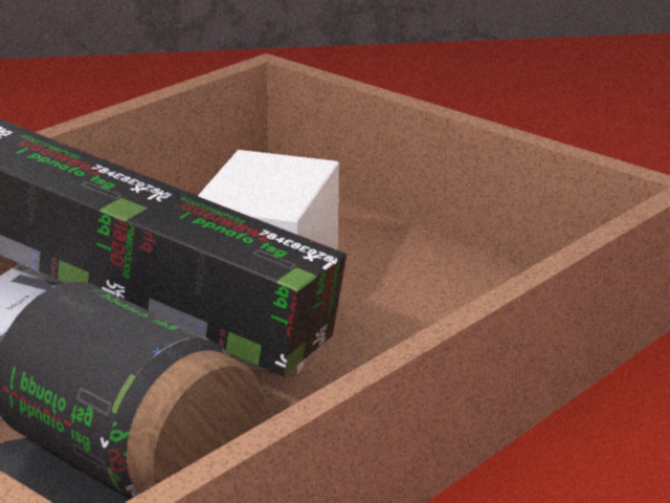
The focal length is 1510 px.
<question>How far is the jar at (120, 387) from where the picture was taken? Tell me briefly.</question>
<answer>The camera is separated from the jar at (120, 387) by 0.587m.</answer>
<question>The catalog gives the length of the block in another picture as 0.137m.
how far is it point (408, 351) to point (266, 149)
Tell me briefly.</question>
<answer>The Euclidean distance from point (408, 351) to point (266, 149) measures 0.36m.</answer>
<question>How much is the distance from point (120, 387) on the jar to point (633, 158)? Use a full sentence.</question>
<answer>The direct distance between point (120, 387) on the jar and point (633, 158) works out to 0.493m.</answer>
